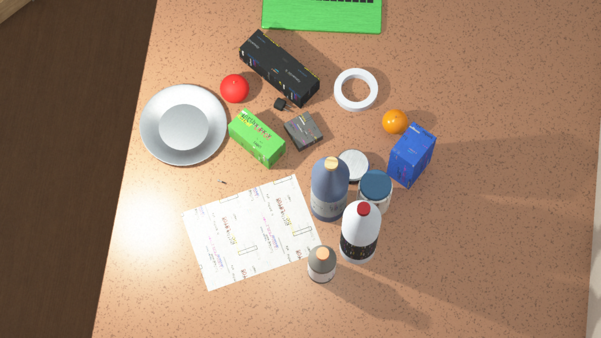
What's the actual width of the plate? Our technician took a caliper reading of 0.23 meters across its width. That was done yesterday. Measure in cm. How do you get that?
True size = 23.0 cm, as given
So the width is 23.0 cm.
